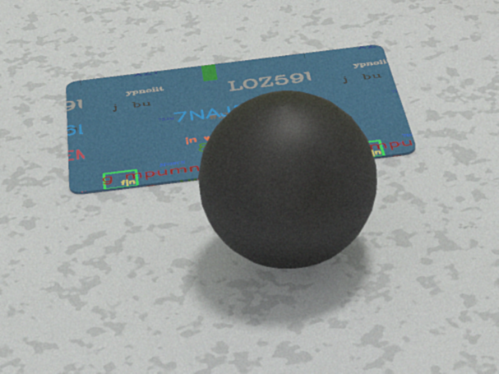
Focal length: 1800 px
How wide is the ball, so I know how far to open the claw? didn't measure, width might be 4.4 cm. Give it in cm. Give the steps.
Distance: about 39.4 cm
Edges: (198, 179), (376, 179)
Size in the image = 376 - 198 = 178 px
Physical size = distance * size in the image / focal length = 39.4 * 178 / 1800 = 3.9 cm
